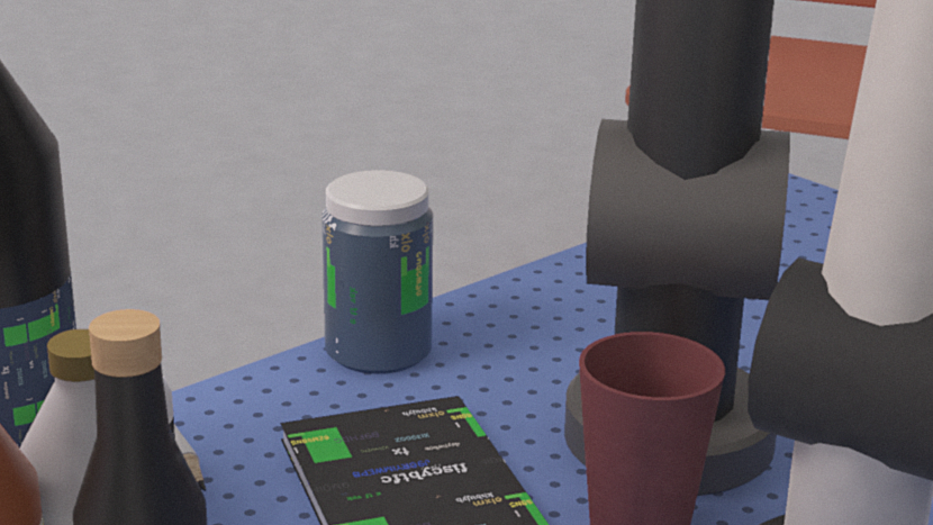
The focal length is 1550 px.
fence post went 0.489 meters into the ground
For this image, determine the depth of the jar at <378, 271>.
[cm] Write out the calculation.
Actual span ≈ 7.6 cm
Edge pixels: (323, 272), (432, 272)
Span in pixels = 432 - 323 = 109 px
Depth = focal length · actual span / span in pixels = 1550 · 7.6 / 109 = 108.1 cm
